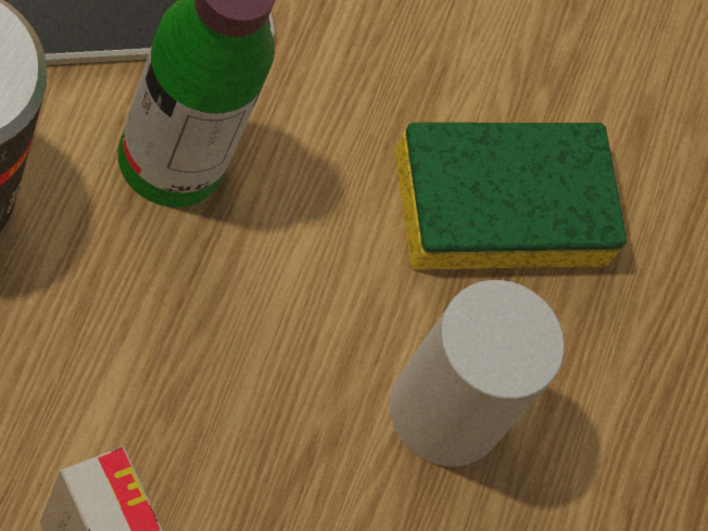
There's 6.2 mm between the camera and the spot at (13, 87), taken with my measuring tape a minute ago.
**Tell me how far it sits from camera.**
That 6.2 mm doesn't fit this picture. I'd estimate 900 mm.

